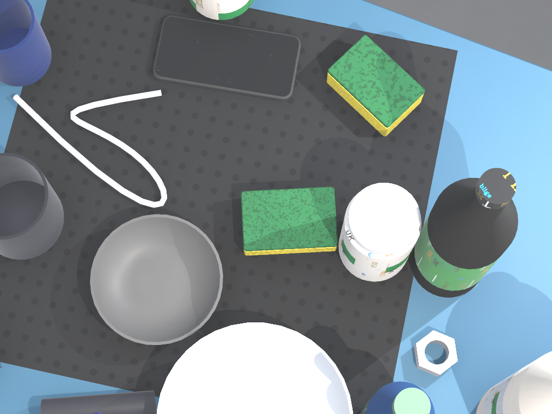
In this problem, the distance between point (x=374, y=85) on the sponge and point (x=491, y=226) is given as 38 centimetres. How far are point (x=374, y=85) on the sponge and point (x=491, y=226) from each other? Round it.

38 centimetres

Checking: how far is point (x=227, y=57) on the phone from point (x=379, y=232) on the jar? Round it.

39 centimetres

